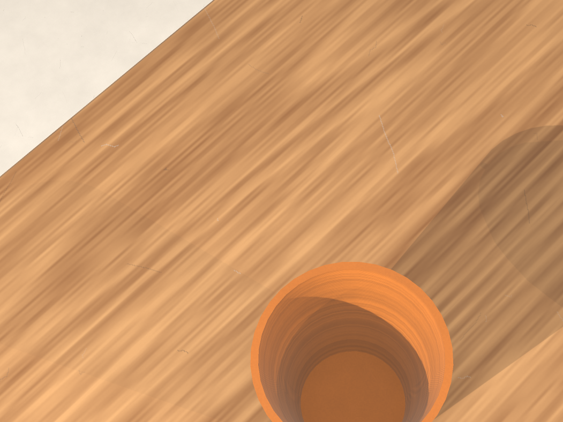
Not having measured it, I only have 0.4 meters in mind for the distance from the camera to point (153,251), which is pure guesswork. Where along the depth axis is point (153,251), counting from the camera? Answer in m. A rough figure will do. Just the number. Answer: 0.48
